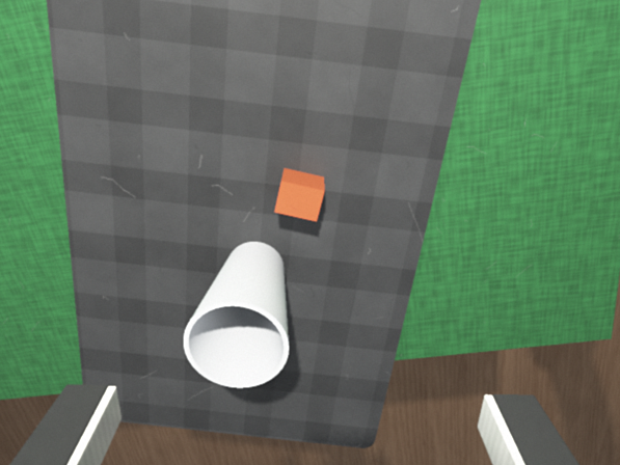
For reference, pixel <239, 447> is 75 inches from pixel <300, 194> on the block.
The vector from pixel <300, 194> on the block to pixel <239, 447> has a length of 75 inches.
